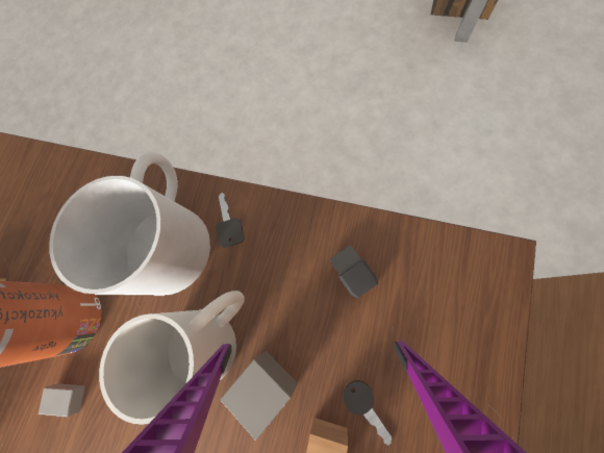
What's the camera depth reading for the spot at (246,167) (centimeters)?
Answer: 134.4 centimetres
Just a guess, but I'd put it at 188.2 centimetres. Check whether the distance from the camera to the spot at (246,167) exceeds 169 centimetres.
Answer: nope
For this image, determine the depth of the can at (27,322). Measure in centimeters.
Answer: 23 centimetres
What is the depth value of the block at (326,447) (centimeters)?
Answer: 22.5 centimetres
